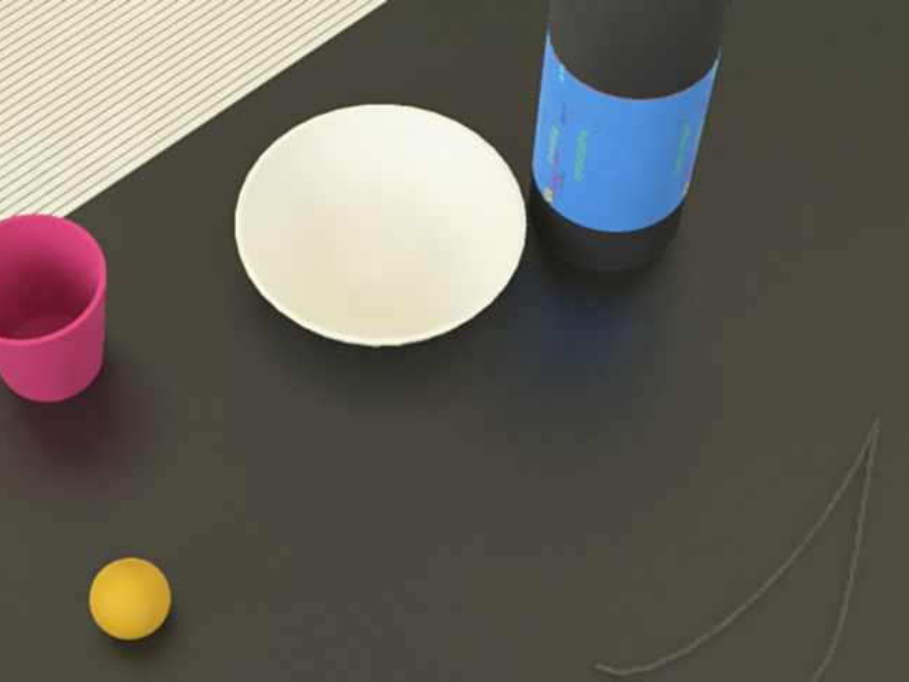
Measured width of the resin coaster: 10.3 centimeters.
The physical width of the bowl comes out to 15.9 centimeters.
